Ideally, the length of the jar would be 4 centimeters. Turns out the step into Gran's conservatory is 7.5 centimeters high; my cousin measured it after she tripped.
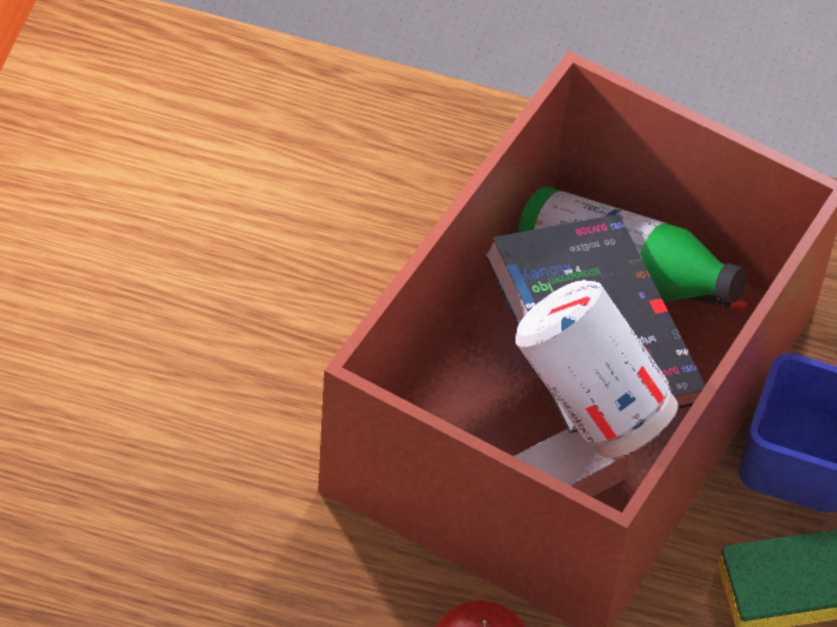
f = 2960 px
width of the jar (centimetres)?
8 centimeters

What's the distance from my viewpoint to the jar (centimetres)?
222 centimeters

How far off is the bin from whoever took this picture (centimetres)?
245 centimeters

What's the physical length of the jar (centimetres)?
14 centimeters

